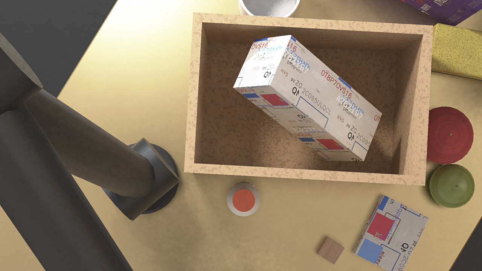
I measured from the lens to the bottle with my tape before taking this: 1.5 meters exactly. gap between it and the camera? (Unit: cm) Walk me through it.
Depth ≈ 150.0 cm (your figure)
No estimate is needed, so the answer is 150.0 cm.
